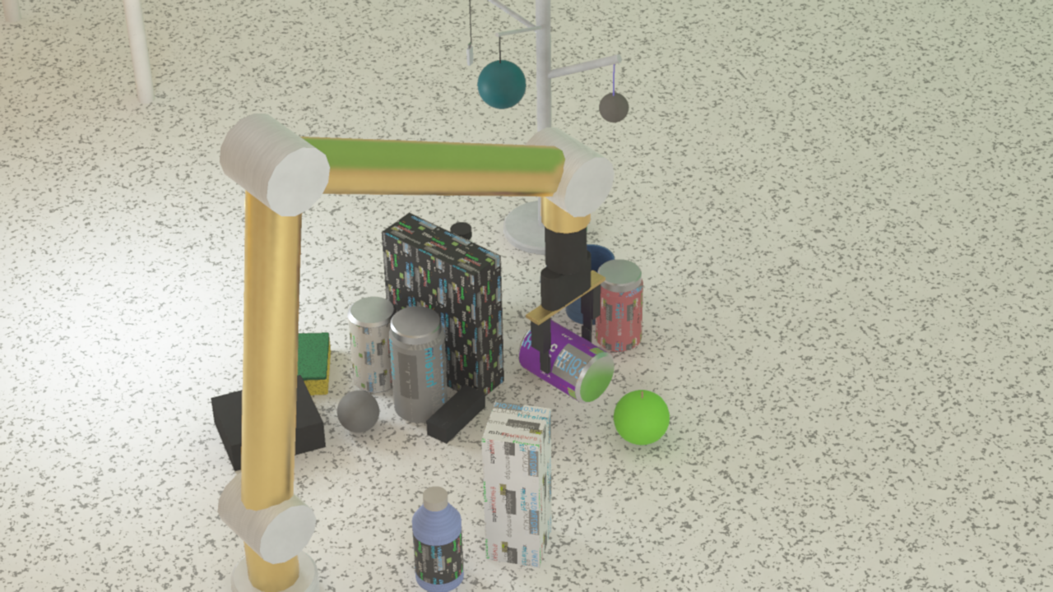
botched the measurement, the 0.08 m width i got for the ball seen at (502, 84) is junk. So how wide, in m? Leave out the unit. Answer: 0.07
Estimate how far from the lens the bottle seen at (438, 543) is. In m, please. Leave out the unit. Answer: 2.51
